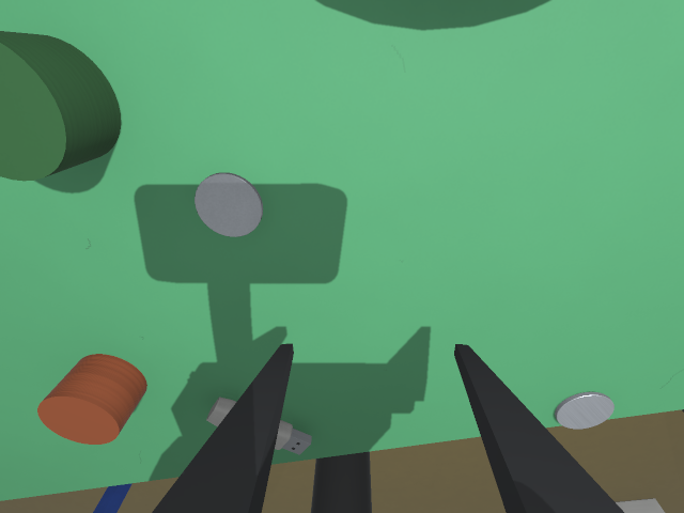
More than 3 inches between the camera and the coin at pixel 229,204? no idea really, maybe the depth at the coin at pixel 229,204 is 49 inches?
Yes.
